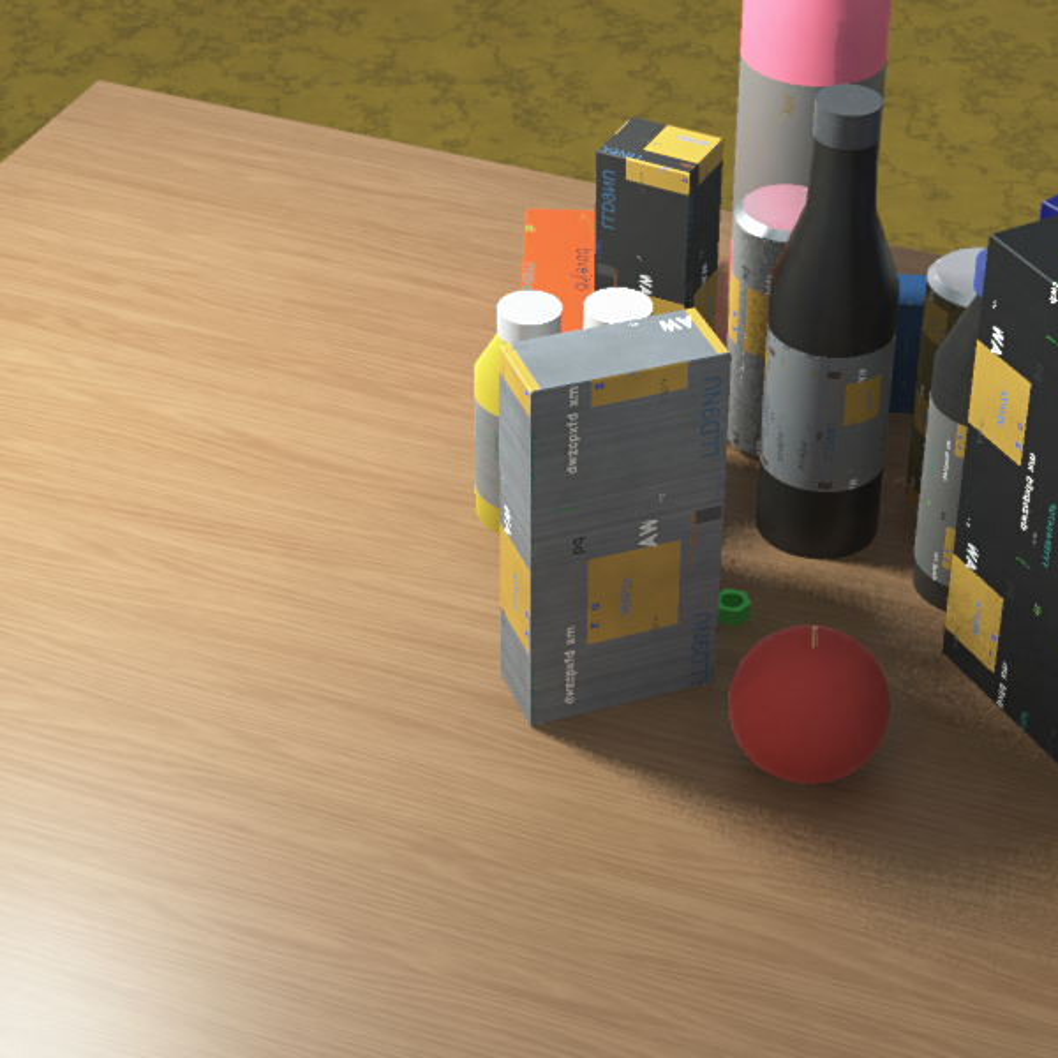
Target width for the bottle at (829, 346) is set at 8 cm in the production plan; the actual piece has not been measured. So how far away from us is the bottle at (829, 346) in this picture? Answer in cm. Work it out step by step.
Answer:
True size ≈ 5.8 cm
Edges: (767, 317), (894, 325)
Size in pixels = √((894 − 767)² + (325 − 317)²) = 127 px
Focal length ≈ 2790 px
Depth = focal length × true size / size in pixels = 2790 × 5.8 / 127 = 127.4 cm
